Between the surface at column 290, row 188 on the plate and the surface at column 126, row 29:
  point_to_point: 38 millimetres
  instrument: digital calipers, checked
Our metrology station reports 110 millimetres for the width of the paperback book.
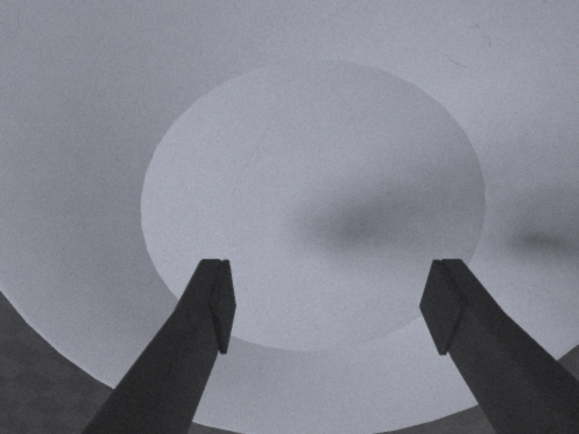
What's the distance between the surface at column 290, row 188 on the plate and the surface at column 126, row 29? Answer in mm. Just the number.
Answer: 38
